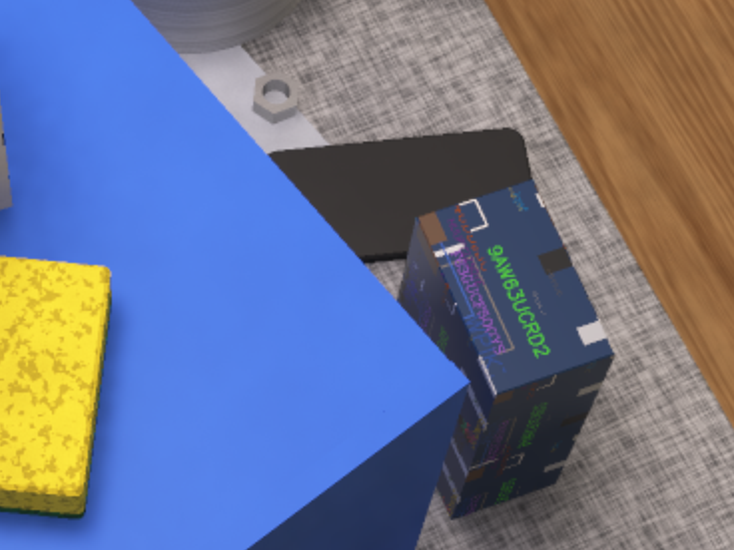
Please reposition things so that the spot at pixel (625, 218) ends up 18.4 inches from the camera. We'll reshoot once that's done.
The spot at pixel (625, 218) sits 93.9 inches from the camera.
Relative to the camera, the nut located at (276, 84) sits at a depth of 55.5 inches.
